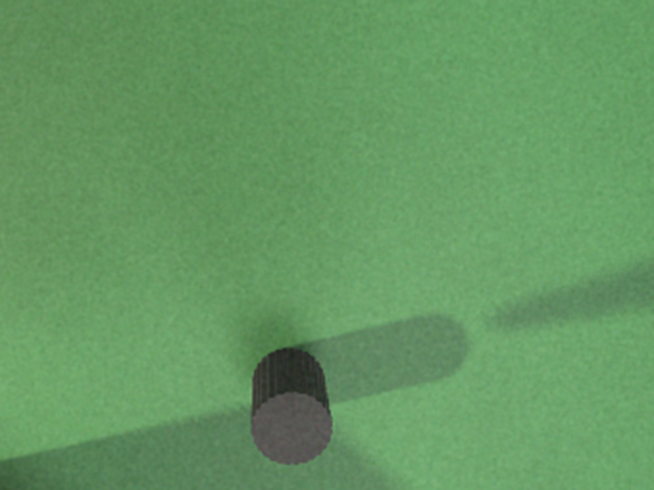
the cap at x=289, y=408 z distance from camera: 145 mm
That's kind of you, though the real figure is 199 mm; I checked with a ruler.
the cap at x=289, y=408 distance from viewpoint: 199 mm
